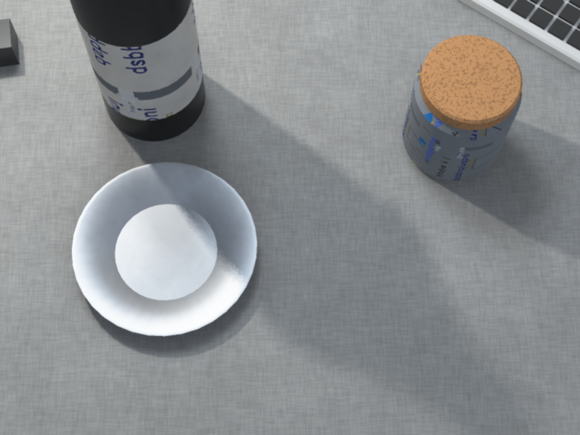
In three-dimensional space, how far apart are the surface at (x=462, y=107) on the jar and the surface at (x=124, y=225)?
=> Approx. 29 centimetres
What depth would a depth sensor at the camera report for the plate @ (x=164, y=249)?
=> Approx. 84 centimetres
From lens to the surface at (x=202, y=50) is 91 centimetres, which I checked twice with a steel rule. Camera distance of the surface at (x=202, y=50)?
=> 91 centimetres
